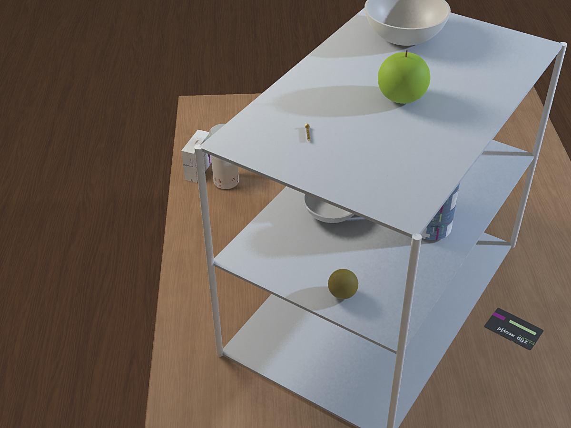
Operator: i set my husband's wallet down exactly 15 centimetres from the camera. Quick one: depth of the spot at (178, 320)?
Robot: 138.4 centimetres
